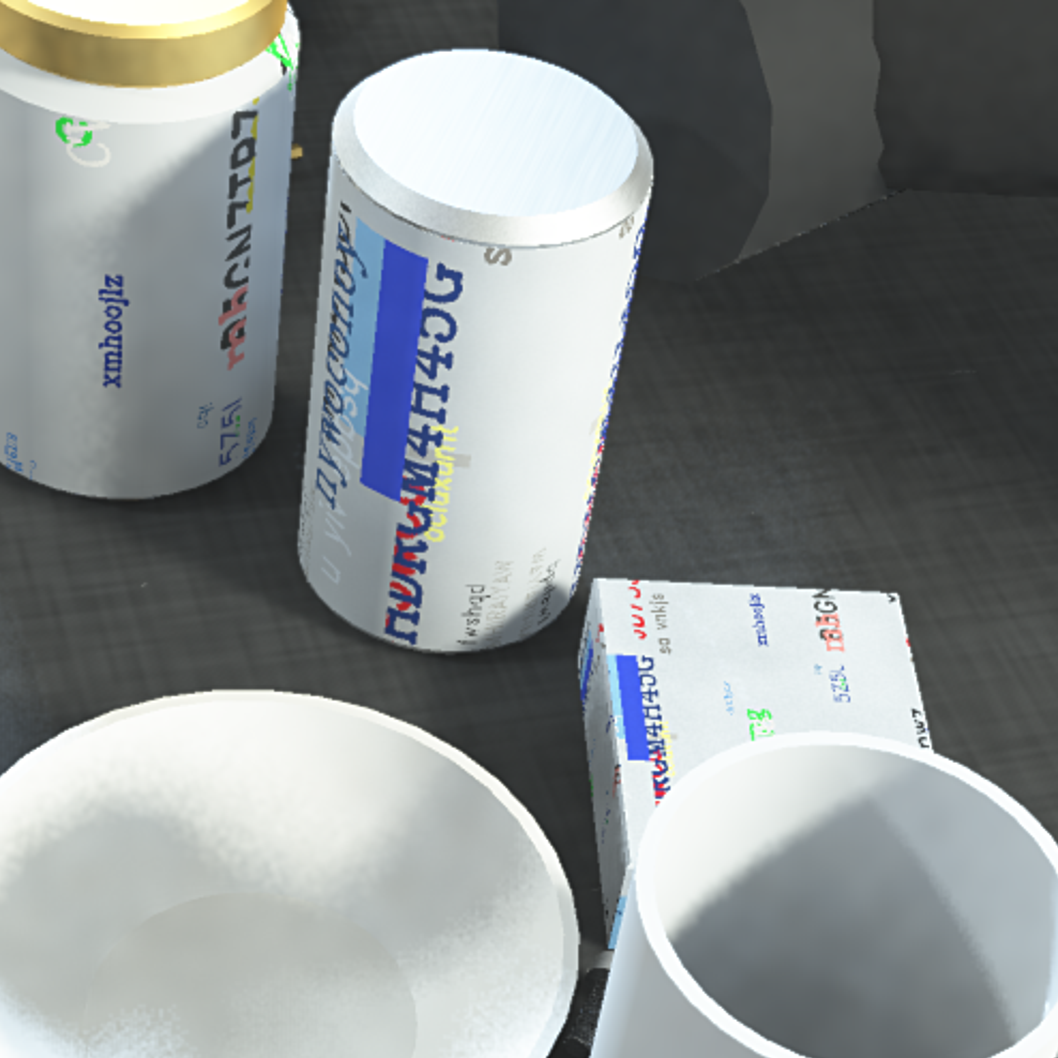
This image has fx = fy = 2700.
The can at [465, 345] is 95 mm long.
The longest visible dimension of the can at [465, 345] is 95 mm.
